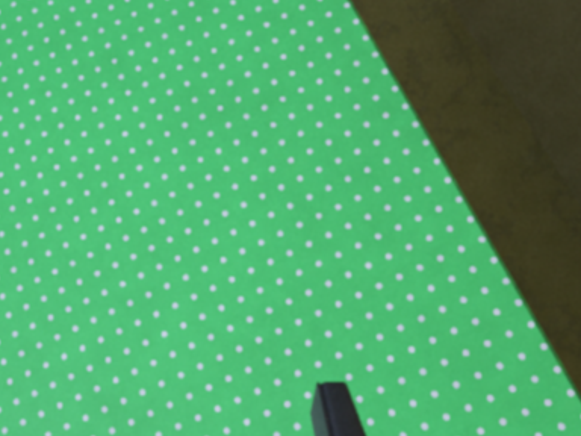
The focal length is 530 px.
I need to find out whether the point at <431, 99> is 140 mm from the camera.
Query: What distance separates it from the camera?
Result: Depth: 872 mm.
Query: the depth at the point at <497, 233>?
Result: I'd say 847 mm.
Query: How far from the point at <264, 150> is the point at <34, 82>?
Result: ~121 mm
